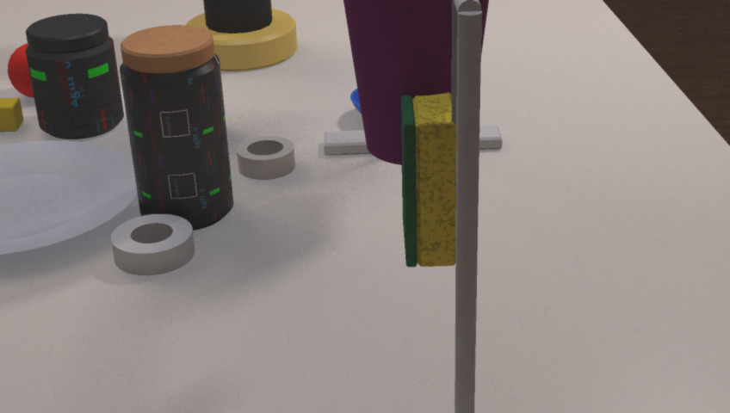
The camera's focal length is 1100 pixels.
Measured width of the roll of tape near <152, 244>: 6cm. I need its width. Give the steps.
Actual size = 6.0 cm (from the question)
So the width is 6.0 cm.
